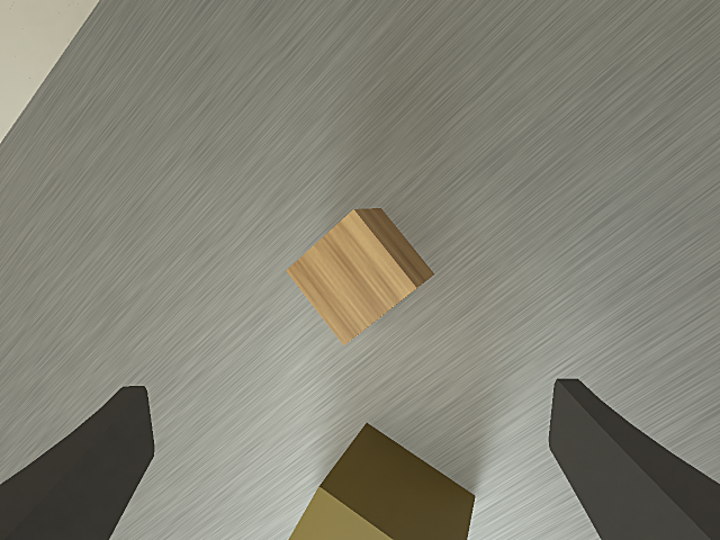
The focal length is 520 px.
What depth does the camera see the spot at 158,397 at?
roughly 19.3 centimetres

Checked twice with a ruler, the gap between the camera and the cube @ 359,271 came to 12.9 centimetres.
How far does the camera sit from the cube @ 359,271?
12.9 centimetres

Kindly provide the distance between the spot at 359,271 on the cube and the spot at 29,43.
roughly 108.3 centimetres

